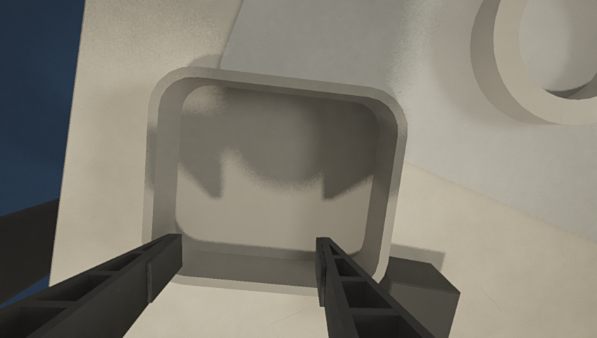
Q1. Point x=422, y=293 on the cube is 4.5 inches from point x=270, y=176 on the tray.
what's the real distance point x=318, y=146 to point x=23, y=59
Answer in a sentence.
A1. As the crow flies, point x=318, y=146 to point x=23, y=59 is 42.7 inches.

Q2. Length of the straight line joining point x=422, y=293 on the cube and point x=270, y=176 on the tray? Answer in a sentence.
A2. A string stretched from point x=422, y=293 on the cube to point x=270, y=176 on the tray would measure 4.5 inches.

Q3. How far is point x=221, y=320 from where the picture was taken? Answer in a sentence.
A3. Relative to the camera, point x=221, y=320 sits at a depth of 8.9 inches.

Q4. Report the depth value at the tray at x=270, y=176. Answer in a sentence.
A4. In camera coordinates, the tray at x=270, y=176 has a depth of 8.3 inches.

